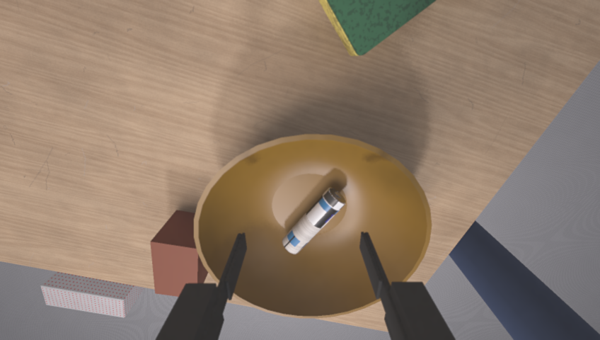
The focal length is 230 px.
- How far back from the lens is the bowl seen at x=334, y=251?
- 212 millimetres
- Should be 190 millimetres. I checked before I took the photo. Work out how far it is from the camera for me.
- 190 millimetres
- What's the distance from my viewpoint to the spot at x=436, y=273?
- 1315 millimetres
